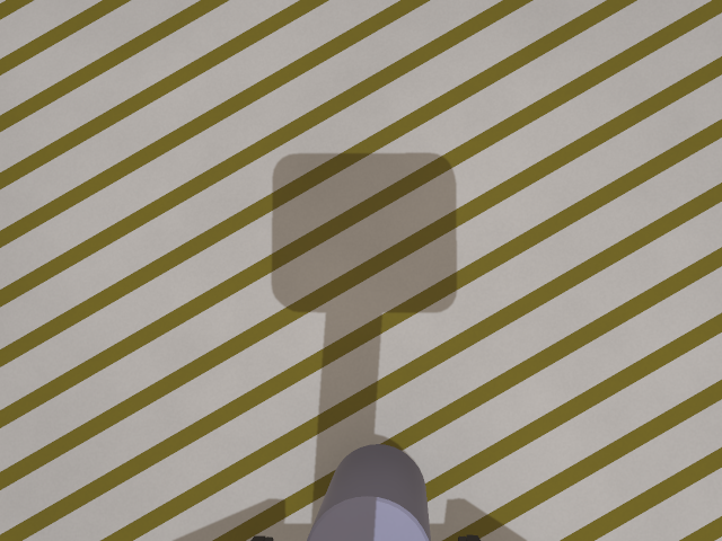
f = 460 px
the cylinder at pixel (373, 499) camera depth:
10 centimeters
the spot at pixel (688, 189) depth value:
13 centimeters
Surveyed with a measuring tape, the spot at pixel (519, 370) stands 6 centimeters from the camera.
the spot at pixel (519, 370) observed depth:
6 centimeters
